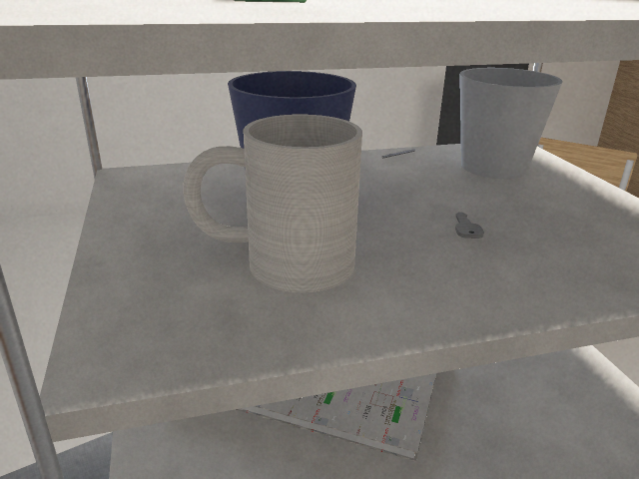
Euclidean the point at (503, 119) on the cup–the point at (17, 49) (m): 0.378
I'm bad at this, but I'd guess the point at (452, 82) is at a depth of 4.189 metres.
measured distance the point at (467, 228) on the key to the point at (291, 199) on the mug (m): 0.157
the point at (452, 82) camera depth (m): 2.583
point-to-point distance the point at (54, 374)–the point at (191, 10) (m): 0.172
